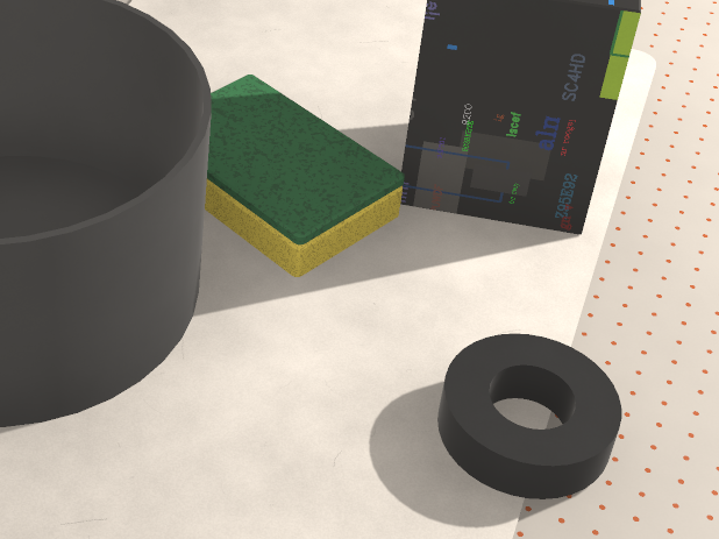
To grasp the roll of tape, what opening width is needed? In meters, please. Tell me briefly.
0.064 metres

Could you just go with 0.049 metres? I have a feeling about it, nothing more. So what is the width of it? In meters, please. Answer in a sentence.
That'd be about 0.064 metres.

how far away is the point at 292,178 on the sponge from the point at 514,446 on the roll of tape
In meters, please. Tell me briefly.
Around 0.161 metres.

